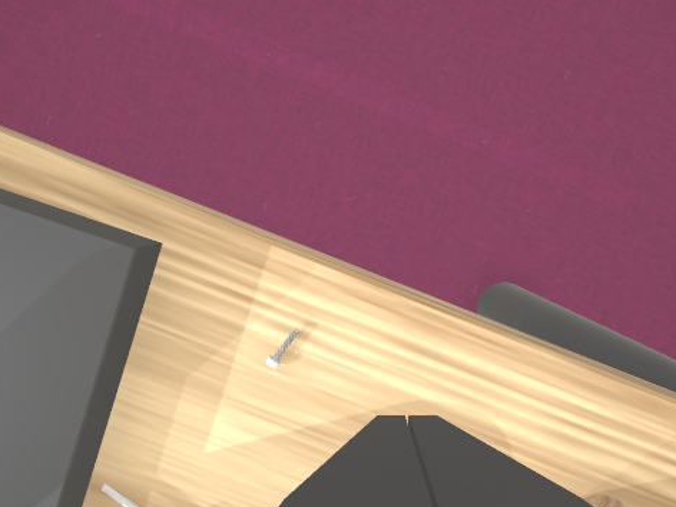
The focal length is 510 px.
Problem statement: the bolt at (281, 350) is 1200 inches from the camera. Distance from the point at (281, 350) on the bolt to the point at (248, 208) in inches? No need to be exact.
26 inches

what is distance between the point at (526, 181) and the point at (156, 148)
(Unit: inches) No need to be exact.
24 inches

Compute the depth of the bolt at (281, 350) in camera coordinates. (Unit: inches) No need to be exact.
It looks closer to 9 inches, so I'd double-check that 1200 inches.

